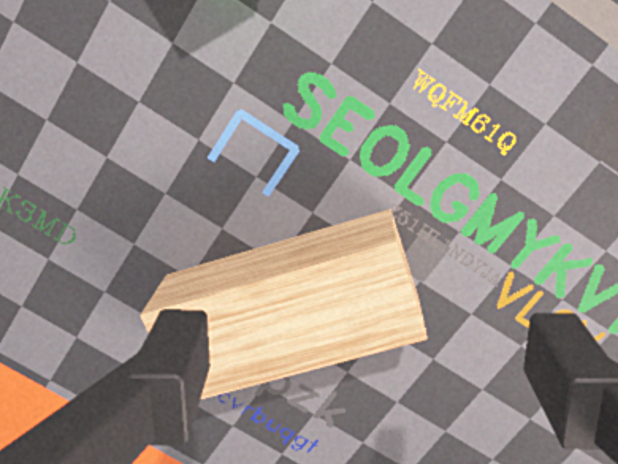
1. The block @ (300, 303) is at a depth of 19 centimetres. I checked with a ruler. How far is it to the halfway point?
9.5 centimetres
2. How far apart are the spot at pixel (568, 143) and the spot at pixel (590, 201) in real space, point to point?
2.2 centimetres
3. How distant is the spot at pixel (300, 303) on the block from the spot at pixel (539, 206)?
8.5 centimetres
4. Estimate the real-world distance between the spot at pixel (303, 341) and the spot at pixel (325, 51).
9 centimetres
